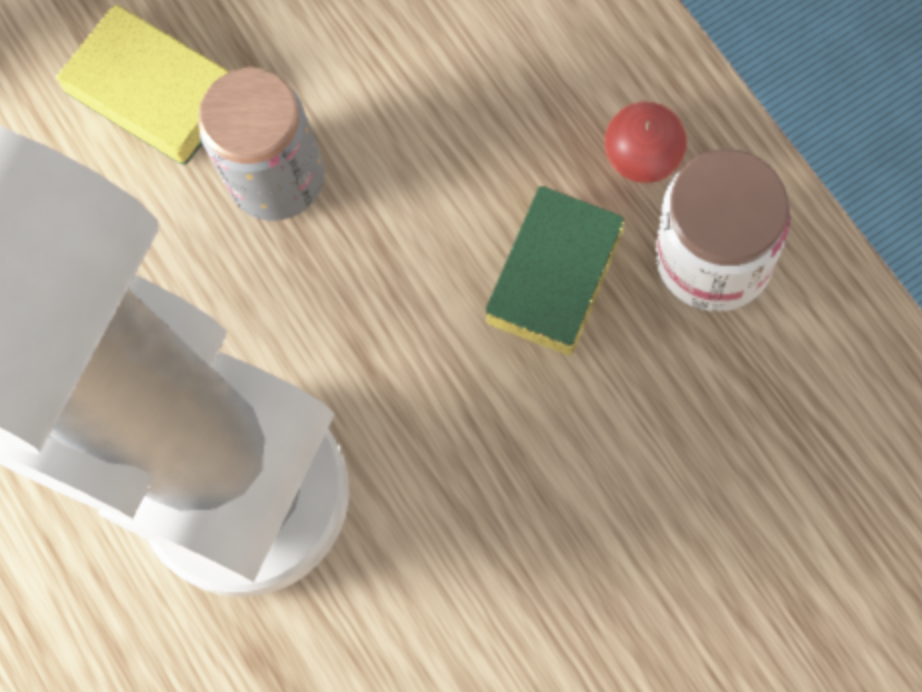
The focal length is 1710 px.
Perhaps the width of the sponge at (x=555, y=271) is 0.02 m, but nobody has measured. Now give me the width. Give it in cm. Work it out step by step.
Distance ≈ 120.6 cm
Edges: (511, 251), (599, 288)
Apparent size = √((599 - 511)² + (288 - 251)²) = 95 px
Actual size = distance · apparent size / focal length = 120.6 · 95 / 1710 = 6.7 cm
